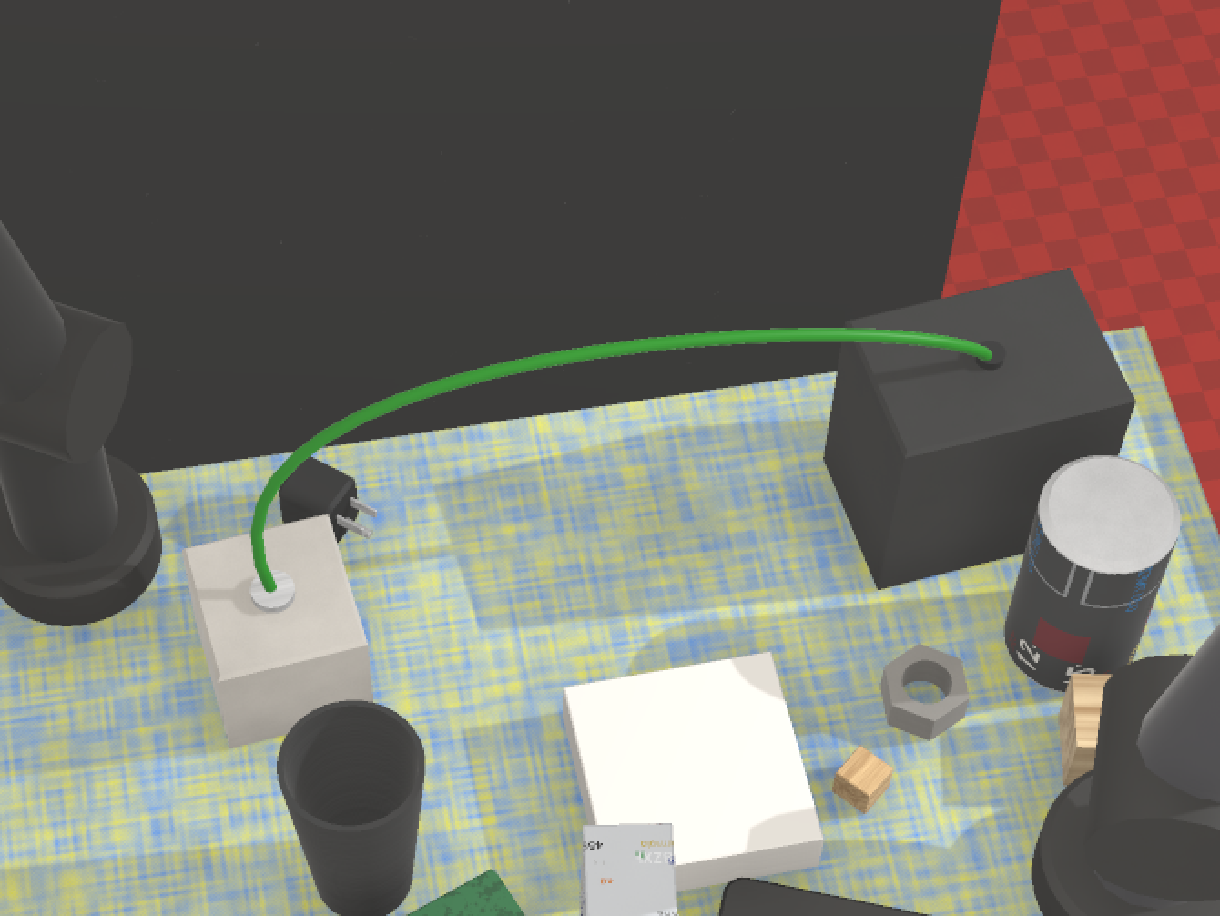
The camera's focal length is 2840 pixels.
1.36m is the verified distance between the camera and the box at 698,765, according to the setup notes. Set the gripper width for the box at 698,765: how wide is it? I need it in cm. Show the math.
Distance from the camera ≈ 136.0 cm (as stated)
Edges: (581, 796), (799, 757)
Size in pixels = √((799 − 581)² + (796 − 757)²) = 221 px
Physical size = distance from the camera × size in pixels / focal length = 136.0 × 221 / 2840 = 10.6 cm
